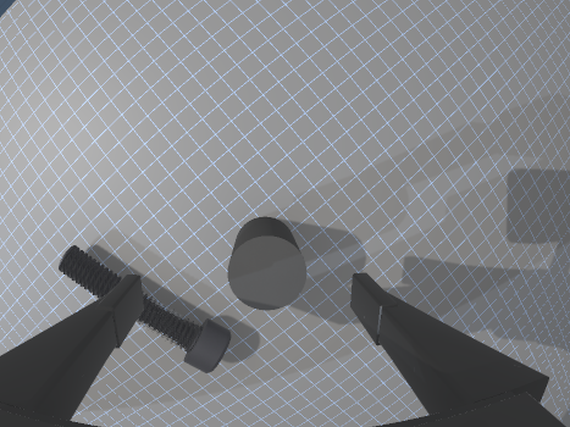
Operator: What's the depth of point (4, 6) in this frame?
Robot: About 38.4cm.
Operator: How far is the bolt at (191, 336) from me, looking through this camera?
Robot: About 19.3cm.
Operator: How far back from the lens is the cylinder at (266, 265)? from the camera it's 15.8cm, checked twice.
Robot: 15.8cm.
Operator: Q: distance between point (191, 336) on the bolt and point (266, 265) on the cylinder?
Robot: About 7.6cm.
